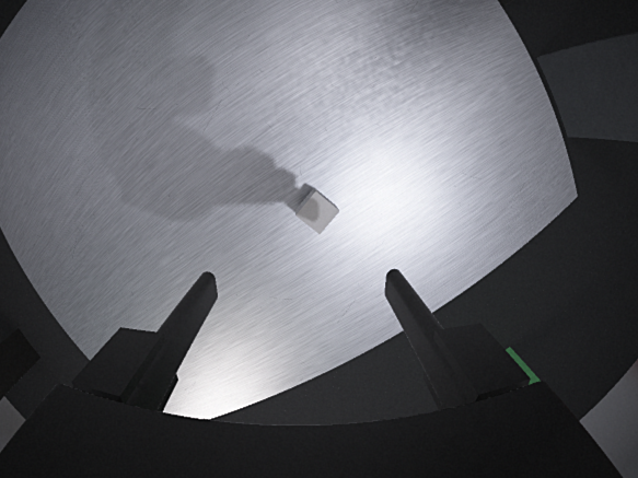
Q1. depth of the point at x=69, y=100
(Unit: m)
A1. Close to 0.205 metres.

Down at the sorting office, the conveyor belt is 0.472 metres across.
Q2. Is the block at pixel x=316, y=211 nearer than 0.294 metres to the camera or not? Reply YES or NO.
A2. YES

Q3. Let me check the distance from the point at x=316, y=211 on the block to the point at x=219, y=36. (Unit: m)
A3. Straight line: 0.188 metres.

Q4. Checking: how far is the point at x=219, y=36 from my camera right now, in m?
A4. Its depth is about 0.206 metres.

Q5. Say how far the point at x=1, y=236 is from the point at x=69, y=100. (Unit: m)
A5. Estimated: 2.043 metres.

